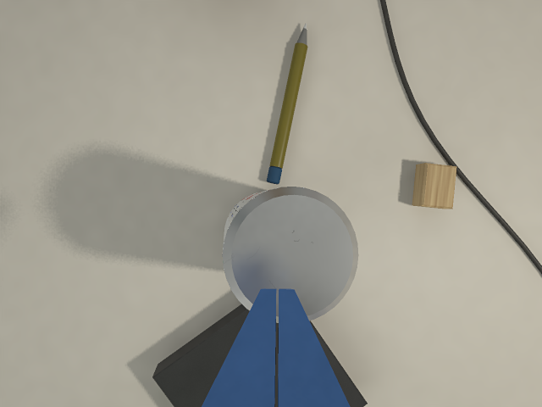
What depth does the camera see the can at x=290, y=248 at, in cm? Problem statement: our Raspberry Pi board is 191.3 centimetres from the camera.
Depth: 18.3 centimetres.
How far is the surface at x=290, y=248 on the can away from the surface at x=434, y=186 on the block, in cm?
Around 17 centimetres.
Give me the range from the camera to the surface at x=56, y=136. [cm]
It's roughly 28.6 centimetres from the lens.
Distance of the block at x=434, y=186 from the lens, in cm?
Its depth is about 30.1 centimetres.
